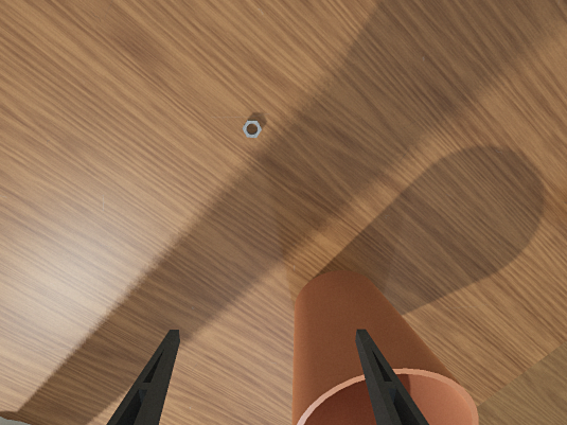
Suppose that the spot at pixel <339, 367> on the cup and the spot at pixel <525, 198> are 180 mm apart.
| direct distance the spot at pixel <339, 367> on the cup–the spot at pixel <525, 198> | 180 mm |
